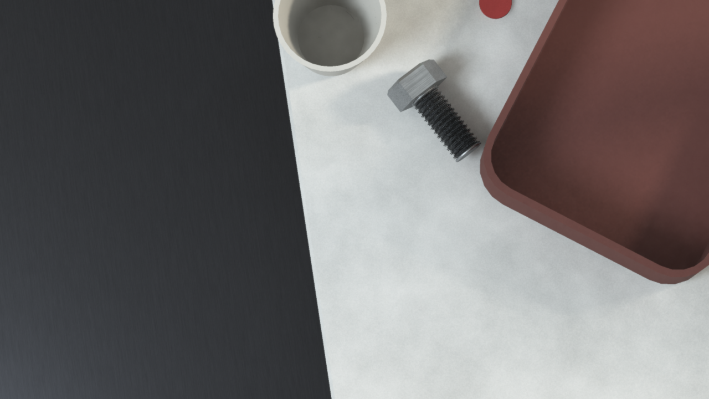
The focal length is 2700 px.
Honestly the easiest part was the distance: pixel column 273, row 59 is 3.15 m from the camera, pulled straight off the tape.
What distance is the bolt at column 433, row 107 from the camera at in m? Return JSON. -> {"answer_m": 2.07}
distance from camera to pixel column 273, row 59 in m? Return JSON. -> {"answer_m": 3.15}
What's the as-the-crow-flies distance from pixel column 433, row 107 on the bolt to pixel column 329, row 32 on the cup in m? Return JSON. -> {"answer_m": 0.1}
